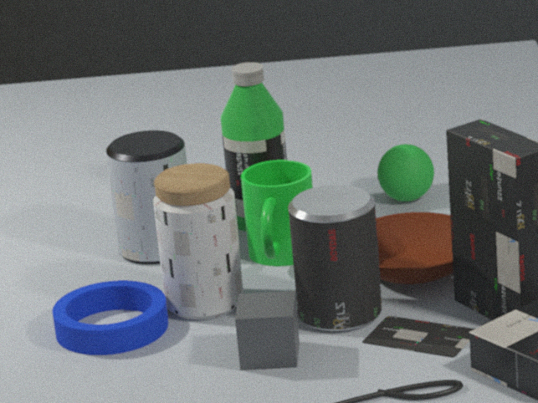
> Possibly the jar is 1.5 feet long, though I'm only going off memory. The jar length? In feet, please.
0.4 feet.
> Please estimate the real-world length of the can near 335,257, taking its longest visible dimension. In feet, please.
0.4 feet.
